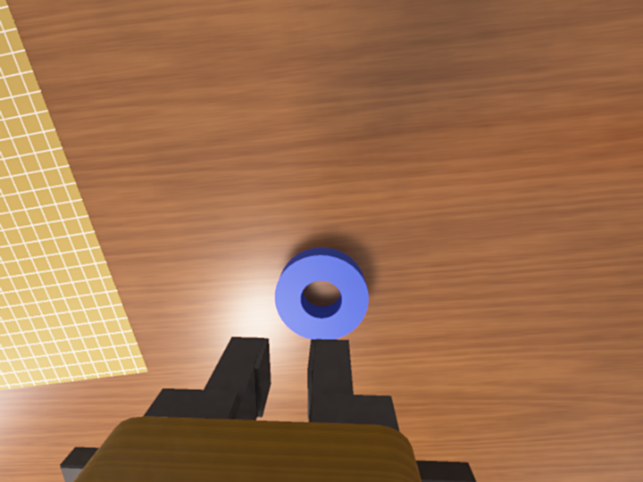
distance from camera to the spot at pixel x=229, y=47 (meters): 0.208
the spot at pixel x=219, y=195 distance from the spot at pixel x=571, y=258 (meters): 0.275
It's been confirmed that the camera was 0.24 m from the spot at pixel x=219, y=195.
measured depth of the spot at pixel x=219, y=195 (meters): 0.24
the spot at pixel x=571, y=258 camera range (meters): 0.244
